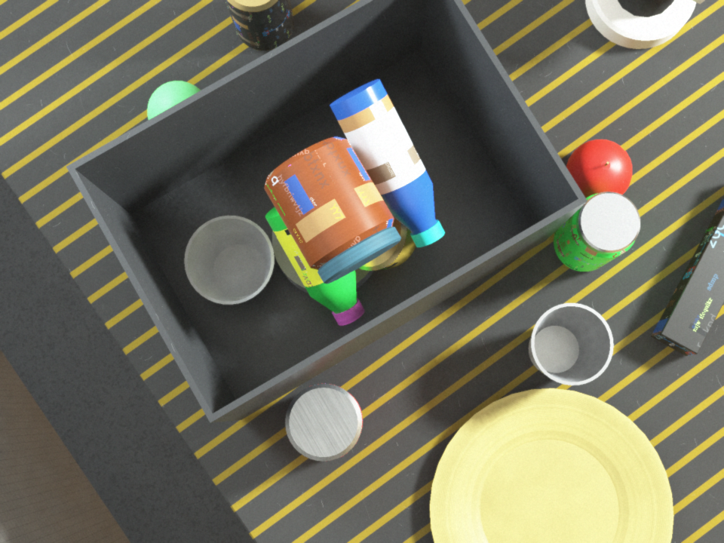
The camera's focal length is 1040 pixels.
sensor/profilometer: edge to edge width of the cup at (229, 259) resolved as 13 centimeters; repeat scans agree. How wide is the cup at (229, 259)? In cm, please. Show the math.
Real span ≈ 13.0 cm (as stated)
Answer: 13.0 cm
